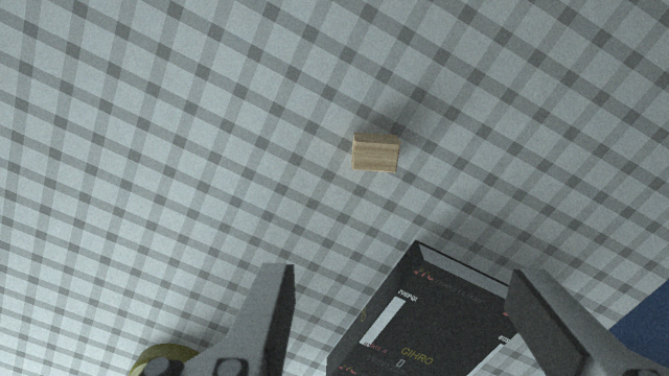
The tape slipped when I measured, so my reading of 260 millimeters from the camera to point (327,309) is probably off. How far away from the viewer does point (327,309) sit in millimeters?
340 millimeters
